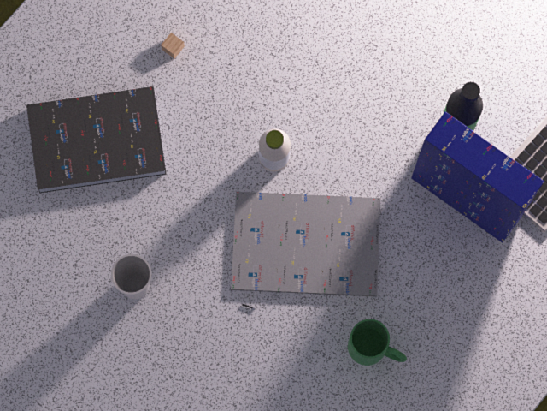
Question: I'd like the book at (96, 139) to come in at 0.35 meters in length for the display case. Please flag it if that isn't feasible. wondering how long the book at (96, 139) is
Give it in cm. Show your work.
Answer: Depth ≈ 338.9 cm
Edge pixels: (32, 149), (159, 130)
Size in the image = √((159 - 32)² + (149 - 130)²) = 128 px
Focal length ≈ 1990 px
Real size = depth · size in the image / focal length = 338.9 · 128 / 1990 = 21.8 cm
